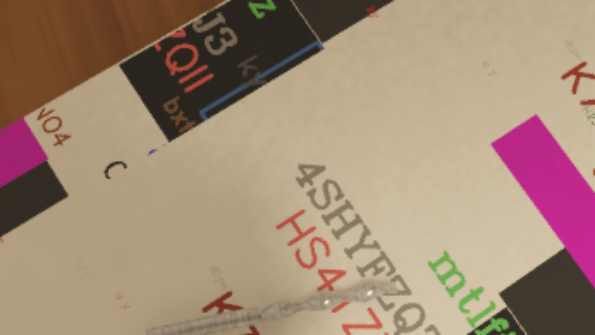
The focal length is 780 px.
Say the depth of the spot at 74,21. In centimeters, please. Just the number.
22
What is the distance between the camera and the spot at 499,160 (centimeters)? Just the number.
20.7
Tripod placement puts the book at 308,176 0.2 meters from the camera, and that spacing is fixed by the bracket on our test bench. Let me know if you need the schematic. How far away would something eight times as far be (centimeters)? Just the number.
160
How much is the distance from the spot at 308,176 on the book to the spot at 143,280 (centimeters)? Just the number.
4.9
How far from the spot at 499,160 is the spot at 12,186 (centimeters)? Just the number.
12.4
